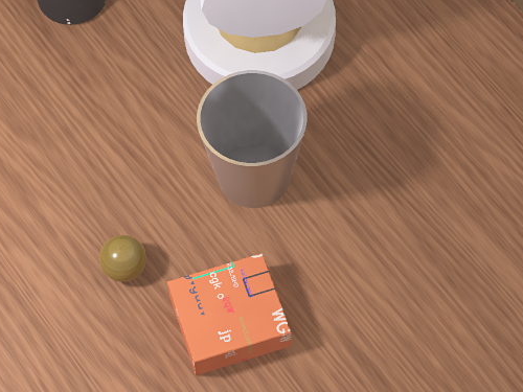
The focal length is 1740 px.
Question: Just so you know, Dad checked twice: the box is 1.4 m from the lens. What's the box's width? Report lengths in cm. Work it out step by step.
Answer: Distance from the camera ~ 140.0 cm (given)
Edges: (181, 328), (279, 298)
Apparent span = sqrt((279 - 181)**2 + (328 - 298)**2) = 102 px
Actual span = distance from the camera * apparent span / focal length = 140.0 * 102 / 1740 = 8.2 cm
